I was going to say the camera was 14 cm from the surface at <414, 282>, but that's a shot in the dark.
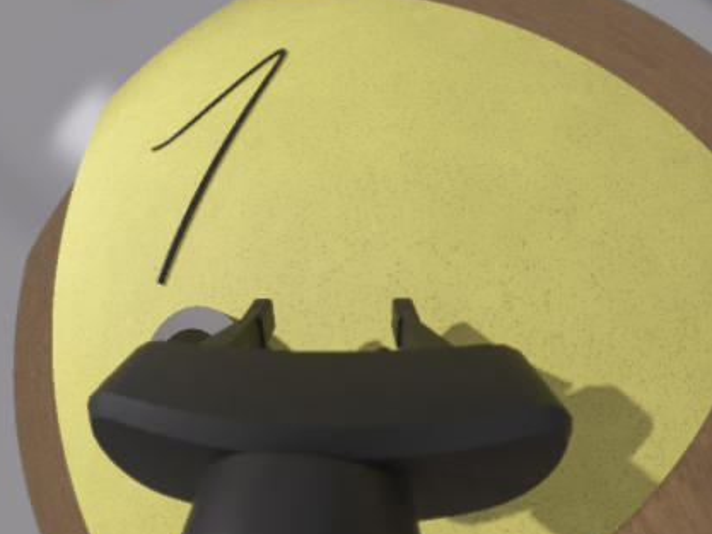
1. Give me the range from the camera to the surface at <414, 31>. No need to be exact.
That's 26 cm.
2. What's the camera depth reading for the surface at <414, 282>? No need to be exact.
Around 15 cm.
